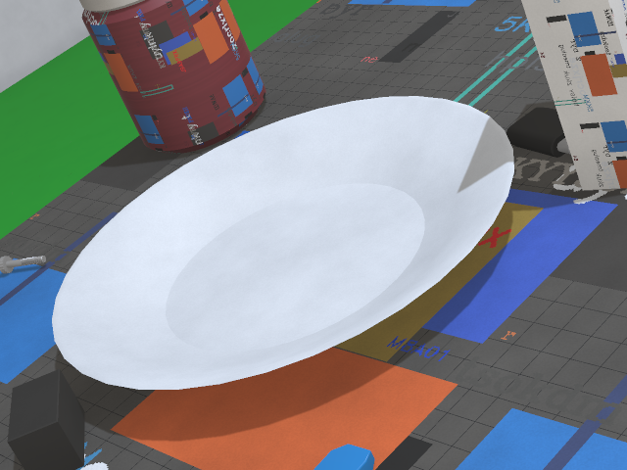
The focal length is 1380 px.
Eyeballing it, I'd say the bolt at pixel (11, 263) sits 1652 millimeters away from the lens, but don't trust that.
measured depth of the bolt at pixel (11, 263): 755 millimeters
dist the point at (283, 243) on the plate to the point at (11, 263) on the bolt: 176 millimeters
